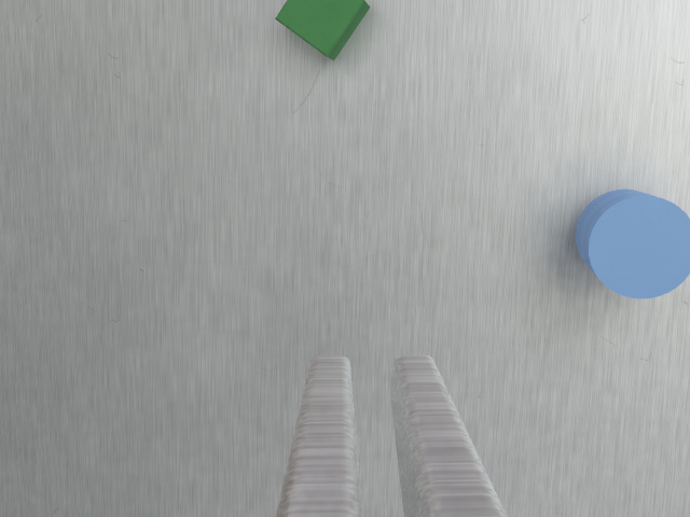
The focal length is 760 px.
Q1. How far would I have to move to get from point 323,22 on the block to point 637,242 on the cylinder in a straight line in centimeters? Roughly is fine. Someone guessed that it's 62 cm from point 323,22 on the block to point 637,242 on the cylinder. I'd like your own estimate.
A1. 17

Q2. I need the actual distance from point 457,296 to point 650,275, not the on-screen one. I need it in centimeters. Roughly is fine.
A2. 9

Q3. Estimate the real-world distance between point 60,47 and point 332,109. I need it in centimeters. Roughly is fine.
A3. 15

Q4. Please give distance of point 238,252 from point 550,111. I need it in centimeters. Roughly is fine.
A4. 17

